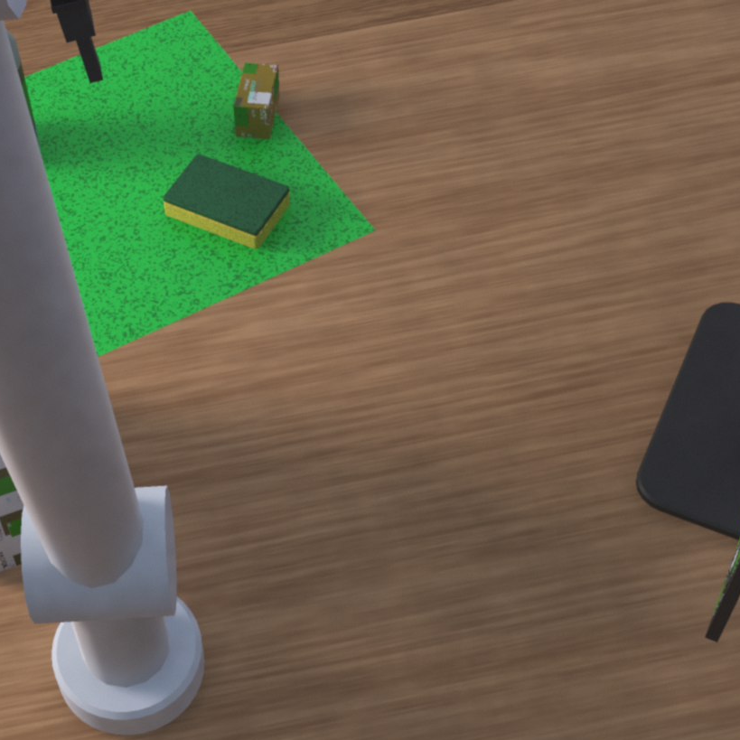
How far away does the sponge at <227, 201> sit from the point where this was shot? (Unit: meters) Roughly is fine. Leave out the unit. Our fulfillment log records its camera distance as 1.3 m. 1.3
